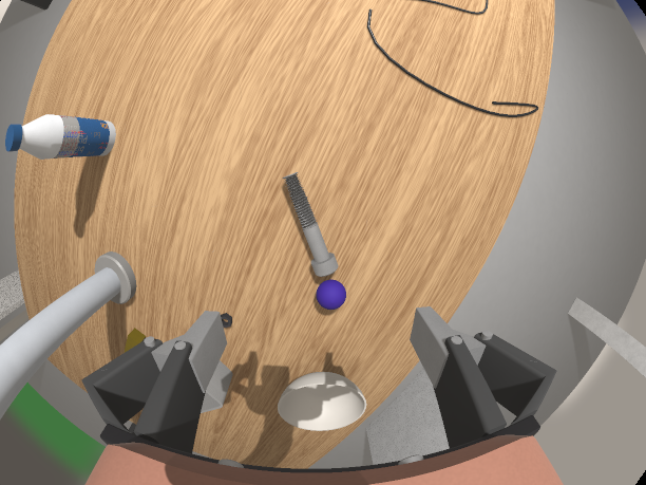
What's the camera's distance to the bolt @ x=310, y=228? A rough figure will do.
approx. 29 centimetres

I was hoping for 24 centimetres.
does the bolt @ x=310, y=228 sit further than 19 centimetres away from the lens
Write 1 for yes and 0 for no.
1

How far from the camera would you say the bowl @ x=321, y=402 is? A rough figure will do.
approx. 40 centimetres

